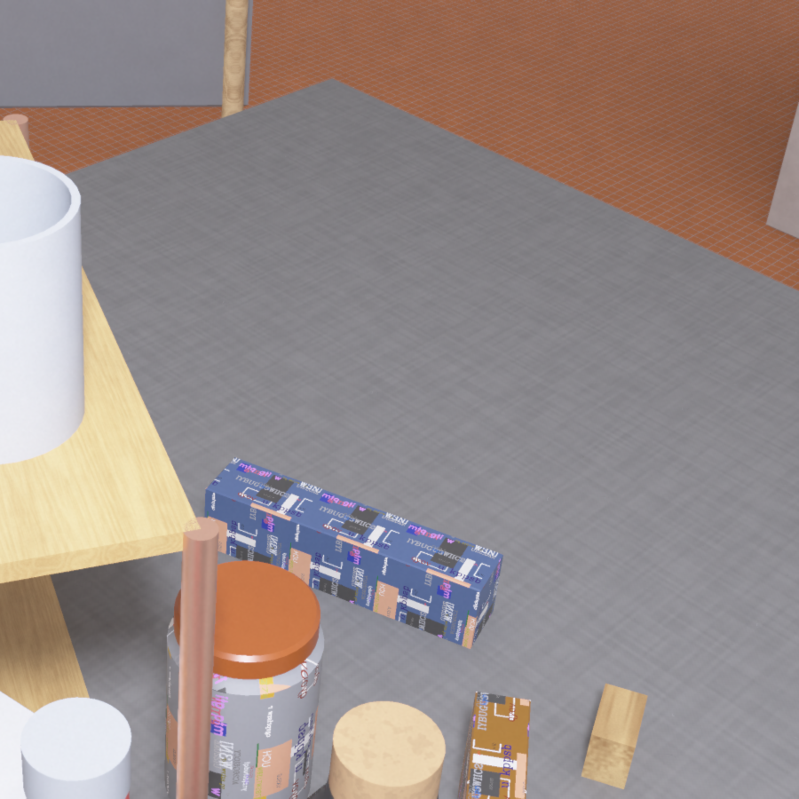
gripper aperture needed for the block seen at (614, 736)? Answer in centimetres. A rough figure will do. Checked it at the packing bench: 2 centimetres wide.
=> 2
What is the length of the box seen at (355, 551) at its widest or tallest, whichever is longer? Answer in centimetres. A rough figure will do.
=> 16
